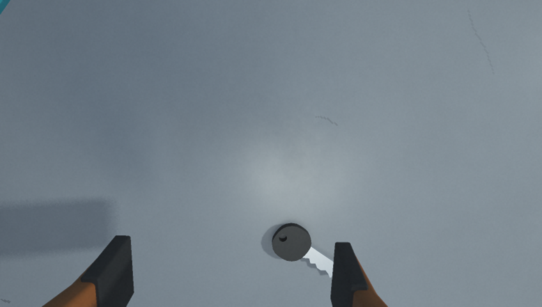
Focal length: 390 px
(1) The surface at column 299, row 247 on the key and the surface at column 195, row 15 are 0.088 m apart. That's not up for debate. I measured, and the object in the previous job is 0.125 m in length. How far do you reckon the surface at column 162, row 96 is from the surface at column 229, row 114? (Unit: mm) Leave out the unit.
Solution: 23
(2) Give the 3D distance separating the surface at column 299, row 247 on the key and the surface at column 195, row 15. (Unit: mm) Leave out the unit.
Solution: 88
